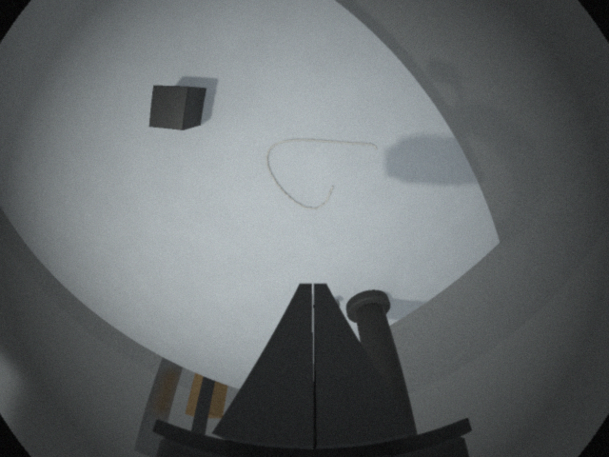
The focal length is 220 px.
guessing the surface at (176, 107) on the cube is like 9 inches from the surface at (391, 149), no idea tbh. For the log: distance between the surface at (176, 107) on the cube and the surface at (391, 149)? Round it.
Looks like 10 inches.
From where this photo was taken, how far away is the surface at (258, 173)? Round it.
About 11 inches from the camera.
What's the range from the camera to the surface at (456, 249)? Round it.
The camera is 14 inches from the surface at (456, 249).
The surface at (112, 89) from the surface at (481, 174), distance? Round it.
roughly 61 inches
